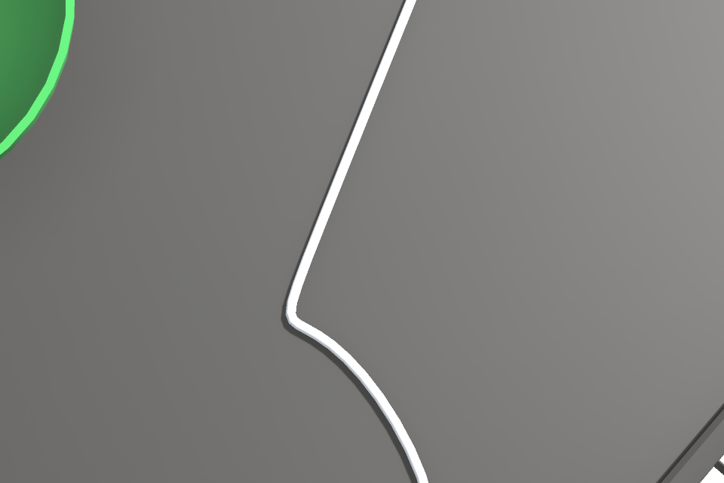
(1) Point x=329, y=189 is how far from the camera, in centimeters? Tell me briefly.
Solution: Its depth is about 66.1 centimetres.
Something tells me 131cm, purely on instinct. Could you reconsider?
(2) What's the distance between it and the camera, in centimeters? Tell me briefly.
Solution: Roughly 66.1 centimetres from the viewpoint.
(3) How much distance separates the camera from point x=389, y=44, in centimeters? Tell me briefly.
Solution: It's about 67.2 centimetres away.
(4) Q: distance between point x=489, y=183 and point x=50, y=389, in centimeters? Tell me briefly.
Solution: About 17 centimetres, straight-line.
